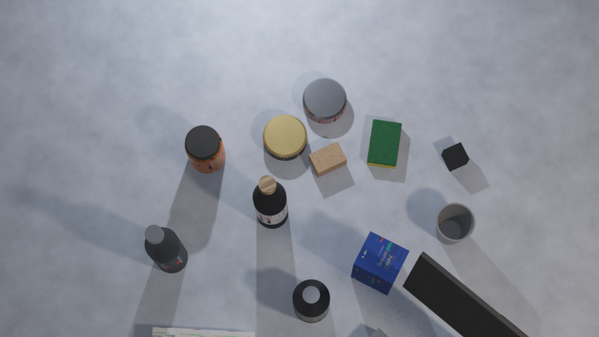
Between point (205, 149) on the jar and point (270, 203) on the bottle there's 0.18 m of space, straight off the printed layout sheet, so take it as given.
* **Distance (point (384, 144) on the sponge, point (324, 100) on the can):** 0.14 m
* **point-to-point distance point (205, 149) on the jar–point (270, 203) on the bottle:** 0.18 m
